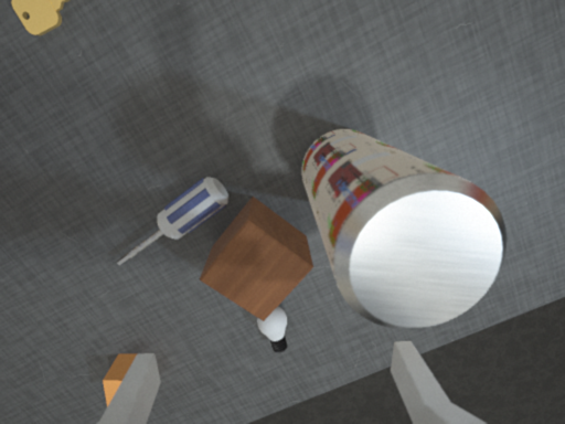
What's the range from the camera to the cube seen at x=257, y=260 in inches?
about 7.6 in
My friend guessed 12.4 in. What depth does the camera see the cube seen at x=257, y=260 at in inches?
about 7.6 in
